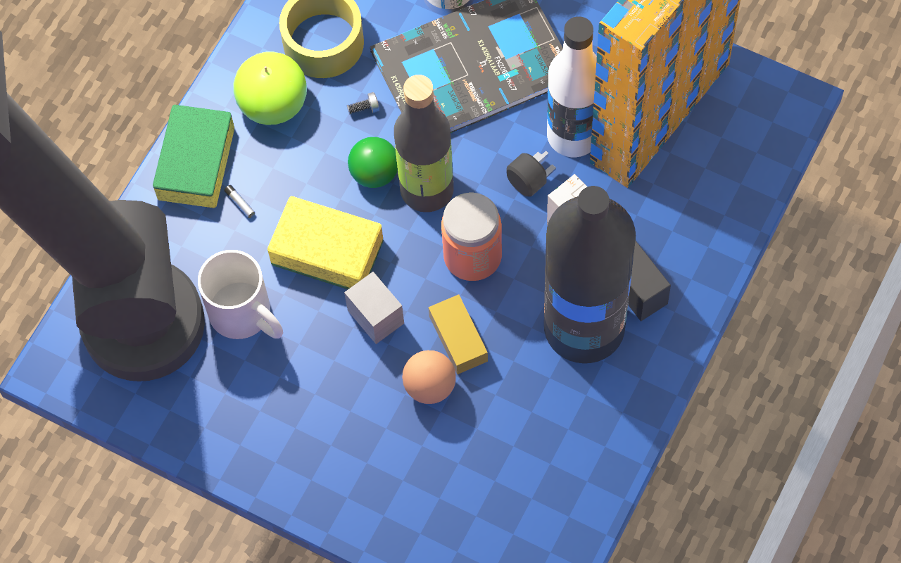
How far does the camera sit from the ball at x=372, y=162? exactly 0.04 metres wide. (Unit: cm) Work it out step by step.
True span = 4.0 cm (from the question)
Edges: (348, 165), (395, 159)
Span in pixels = sqrt((395 - 348)^2 + (165 - 159)^2) = 47 px
Focal length ≈ 2190 px
Depth = focal length * true span / span in pixels = 2190 * 4.0 / 47 = 186.4 cm
